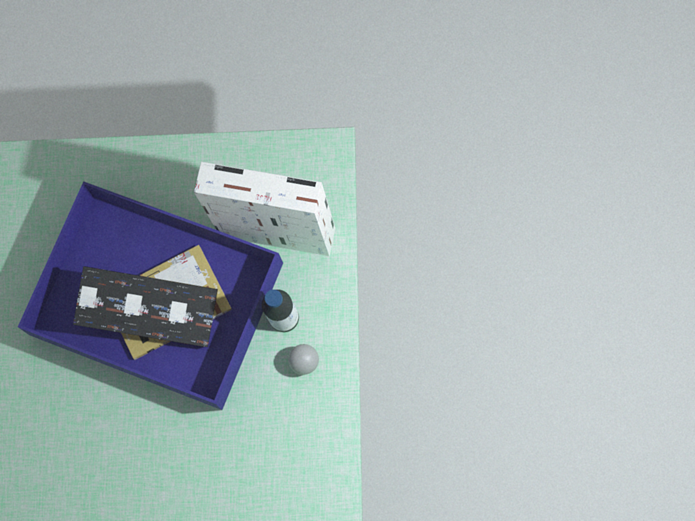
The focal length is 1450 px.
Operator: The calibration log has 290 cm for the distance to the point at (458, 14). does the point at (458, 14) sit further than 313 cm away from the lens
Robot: no
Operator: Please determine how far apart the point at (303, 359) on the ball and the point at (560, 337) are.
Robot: roughly 74 cm
